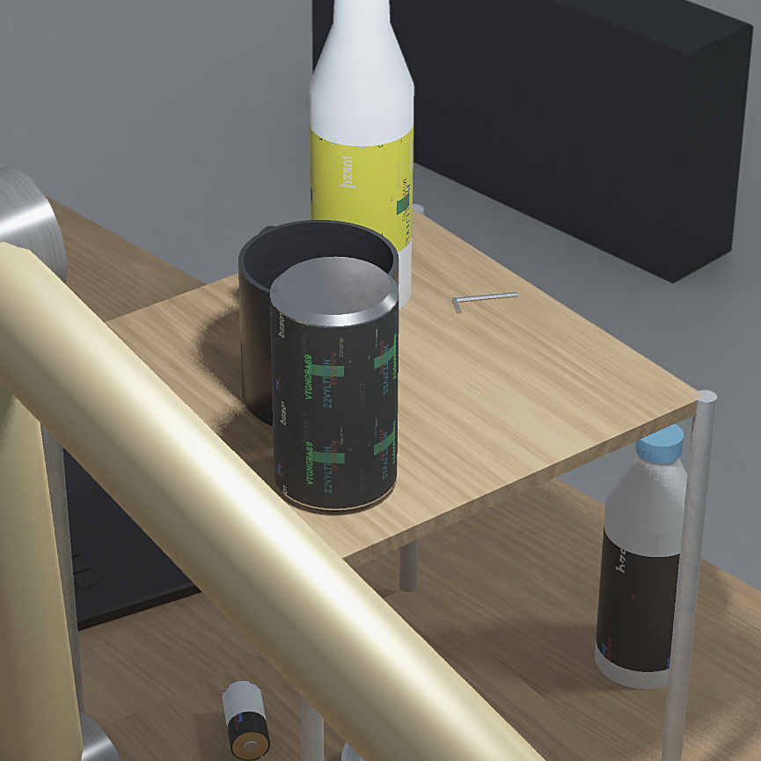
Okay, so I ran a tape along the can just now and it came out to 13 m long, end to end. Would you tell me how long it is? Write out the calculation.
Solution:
13 m can't be right, so I'll go by the picture.
Depth ~ 125.1 cm
Edges: (334, 257), (334, 511)
Size in the image = 511 - 257 = 254 px
Focal length ~ 2400 px
True size = depth * size in the image / focal length = 125.1 * 254 / 2400 = 13.2 cm
